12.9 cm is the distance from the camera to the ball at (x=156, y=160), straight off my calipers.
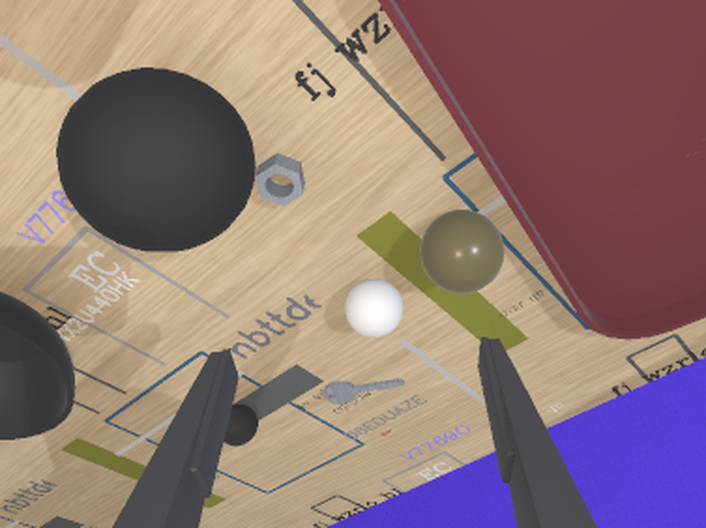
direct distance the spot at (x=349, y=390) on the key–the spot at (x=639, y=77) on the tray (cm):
18
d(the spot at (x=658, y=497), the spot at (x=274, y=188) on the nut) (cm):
37.6
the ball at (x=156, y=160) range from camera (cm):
12.9
